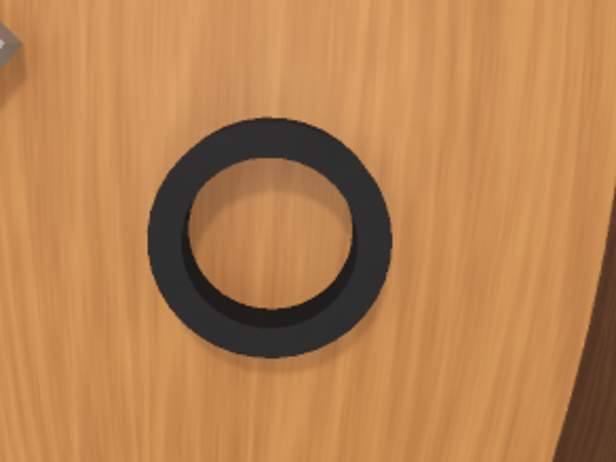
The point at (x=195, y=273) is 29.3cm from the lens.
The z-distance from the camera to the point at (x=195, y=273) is 29.3cm.
